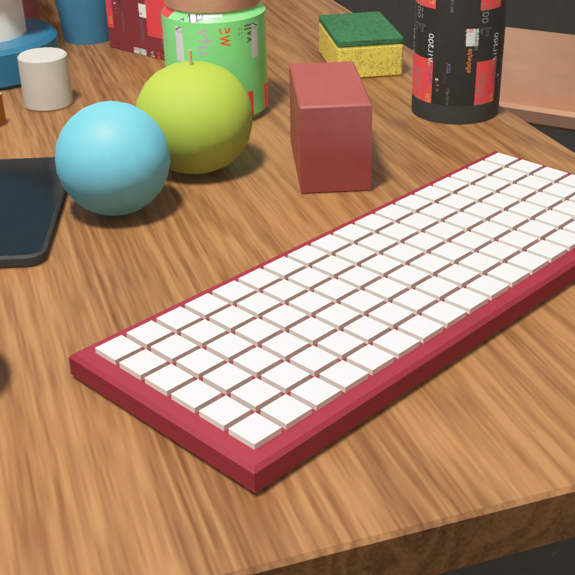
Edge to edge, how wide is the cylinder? 4 cm
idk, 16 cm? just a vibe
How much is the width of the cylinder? 4 cm
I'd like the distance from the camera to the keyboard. 52.3 cm
